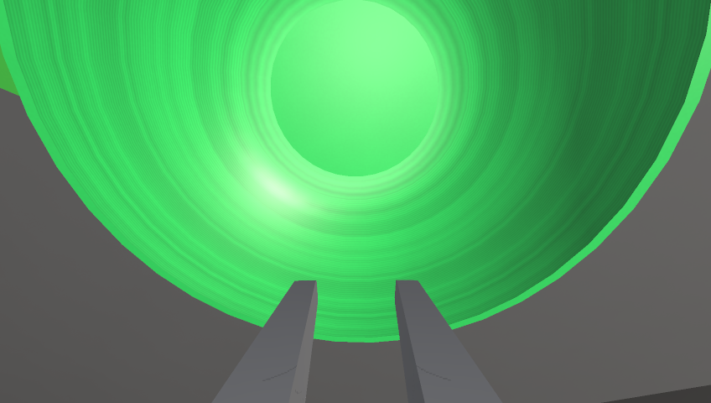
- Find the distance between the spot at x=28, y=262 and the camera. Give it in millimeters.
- 174mm
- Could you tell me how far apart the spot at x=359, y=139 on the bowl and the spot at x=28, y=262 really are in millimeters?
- 212mm
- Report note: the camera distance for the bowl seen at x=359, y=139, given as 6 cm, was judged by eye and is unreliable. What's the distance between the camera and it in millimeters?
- 123mm
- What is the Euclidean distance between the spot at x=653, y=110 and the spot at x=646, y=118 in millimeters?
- 2mm
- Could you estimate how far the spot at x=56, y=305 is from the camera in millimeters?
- 192mm
